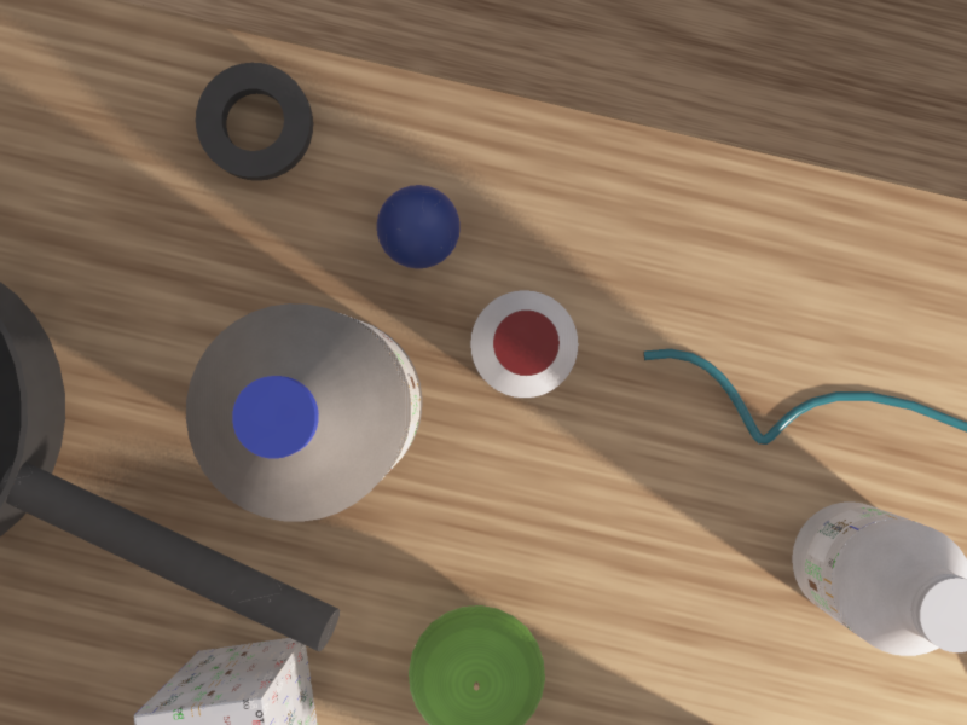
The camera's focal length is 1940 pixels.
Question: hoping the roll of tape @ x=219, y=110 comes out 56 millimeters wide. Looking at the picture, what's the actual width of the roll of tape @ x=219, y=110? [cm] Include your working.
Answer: Distance: about 99.7 cm
Endpoints: (196, 122), (312, 122)
Apparent size = 312 - 196 = 116 px
Physical size = distance * apparent size / focal length = 99.7 * 116 / 1940 = 6.0 cm
